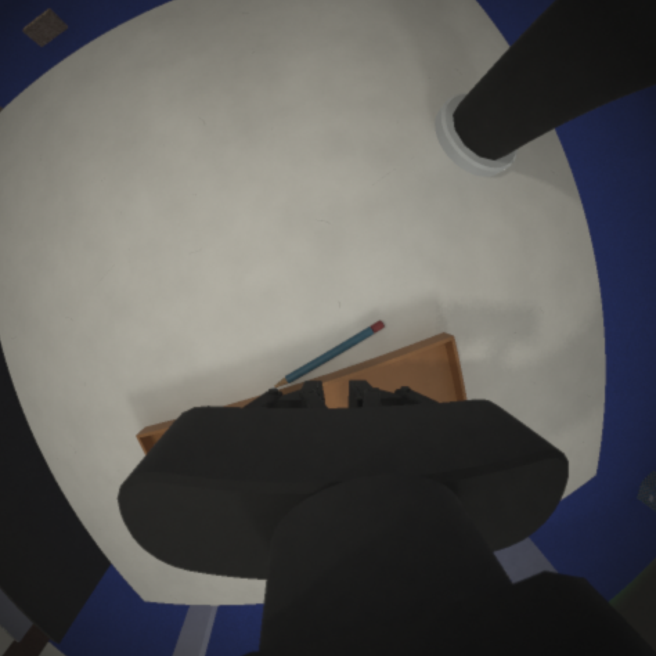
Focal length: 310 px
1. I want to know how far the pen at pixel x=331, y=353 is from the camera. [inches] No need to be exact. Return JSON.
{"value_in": 11}
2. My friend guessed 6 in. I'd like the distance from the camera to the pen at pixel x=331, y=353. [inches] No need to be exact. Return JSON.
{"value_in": 11}
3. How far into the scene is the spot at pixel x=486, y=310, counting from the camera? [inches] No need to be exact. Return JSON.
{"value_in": 11}
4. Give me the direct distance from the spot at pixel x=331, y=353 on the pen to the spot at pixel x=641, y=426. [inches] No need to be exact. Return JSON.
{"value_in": 91}
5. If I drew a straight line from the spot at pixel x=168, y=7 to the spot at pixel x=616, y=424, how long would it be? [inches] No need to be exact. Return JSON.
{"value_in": 90}
